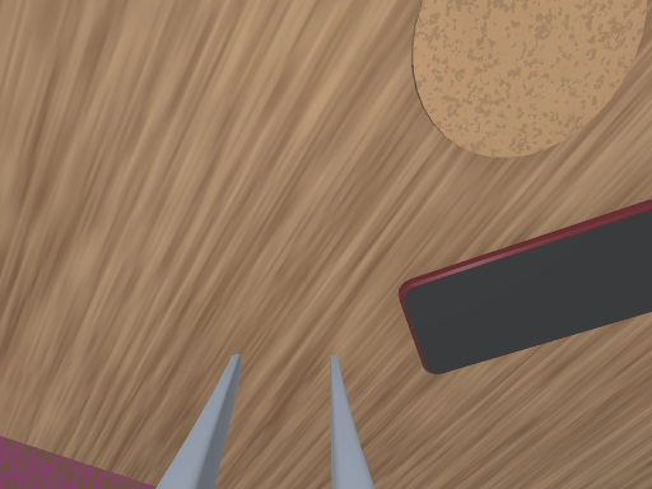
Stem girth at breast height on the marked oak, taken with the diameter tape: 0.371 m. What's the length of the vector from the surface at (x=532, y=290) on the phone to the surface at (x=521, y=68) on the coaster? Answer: 0.122 m
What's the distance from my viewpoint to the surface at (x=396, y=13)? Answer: 0.168 m
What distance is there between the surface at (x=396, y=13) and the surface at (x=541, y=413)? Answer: 0.28 m
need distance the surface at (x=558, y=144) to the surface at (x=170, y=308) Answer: 0.233 m
